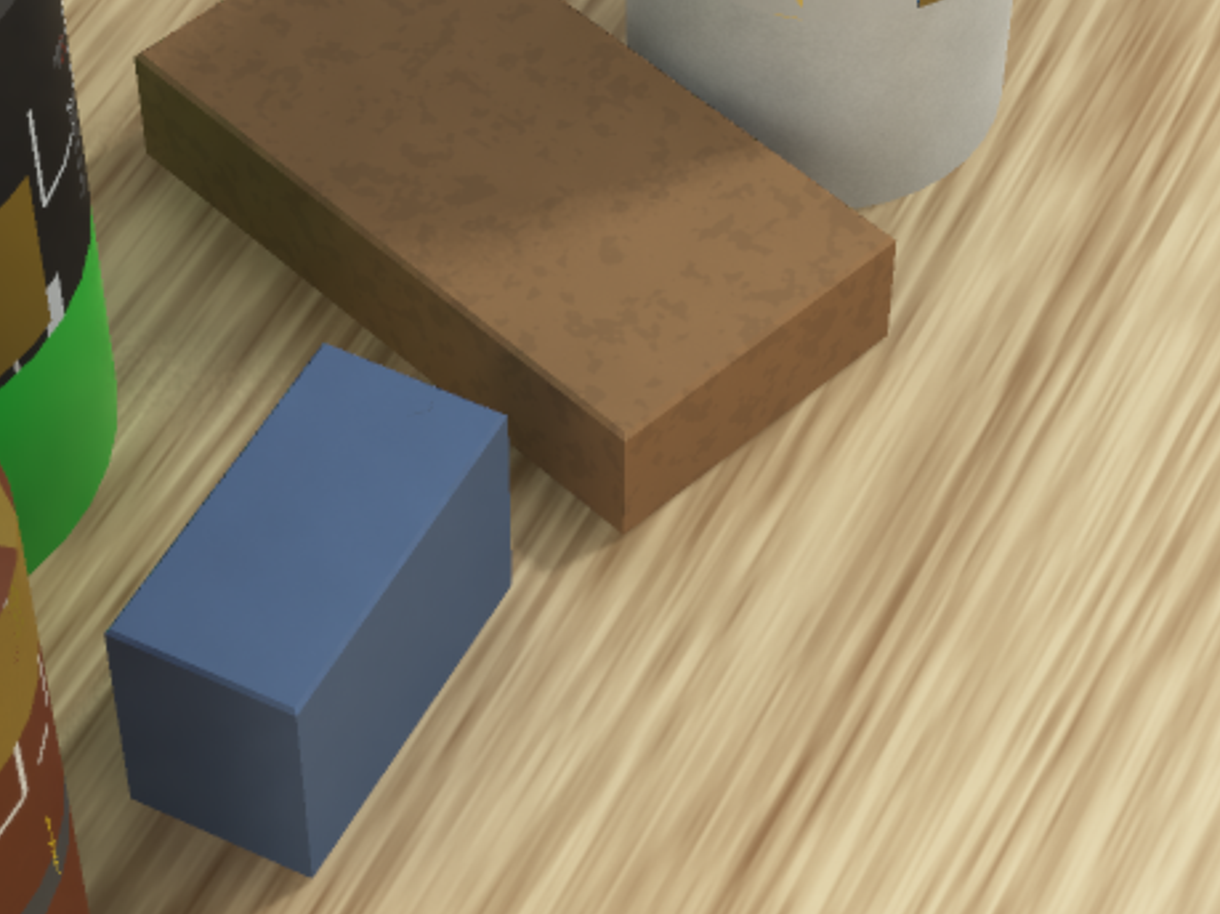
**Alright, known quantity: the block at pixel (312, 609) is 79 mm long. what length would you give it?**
79 mm

